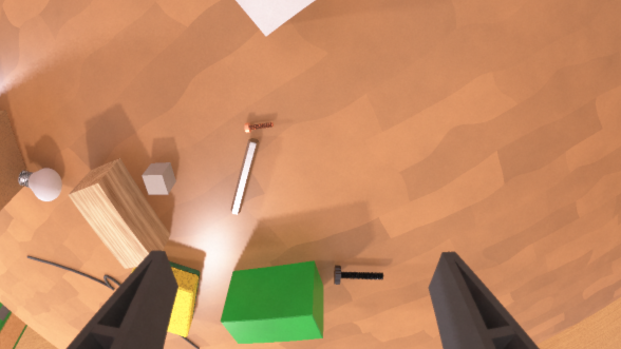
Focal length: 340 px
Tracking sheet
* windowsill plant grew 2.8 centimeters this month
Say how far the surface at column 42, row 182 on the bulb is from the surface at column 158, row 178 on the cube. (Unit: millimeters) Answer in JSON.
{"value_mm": 133}
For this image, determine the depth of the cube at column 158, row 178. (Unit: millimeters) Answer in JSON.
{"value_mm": 260}
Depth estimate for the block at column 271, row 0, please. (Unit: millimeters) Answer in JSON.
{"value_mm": 171}
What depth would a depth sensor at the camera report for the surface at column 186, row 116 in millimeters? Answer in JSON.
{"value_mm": 251}
